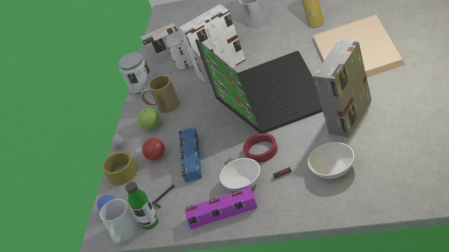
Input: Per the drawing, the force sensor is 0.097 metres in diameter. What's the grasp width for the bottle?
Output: I'd estimate 0.05 metres.
